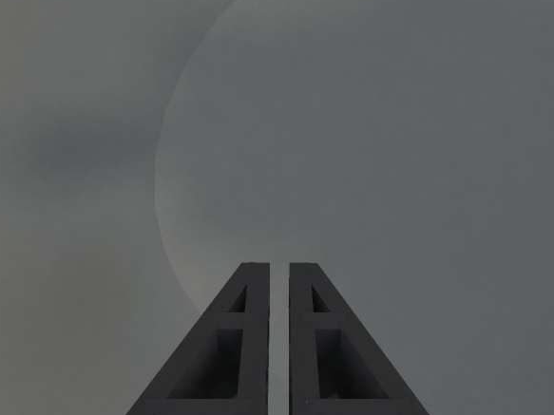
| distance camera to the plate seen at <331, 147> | 14cm |
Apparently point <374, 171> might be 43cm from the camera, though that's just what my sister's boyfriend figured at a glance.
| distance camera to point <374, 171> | 14cm |
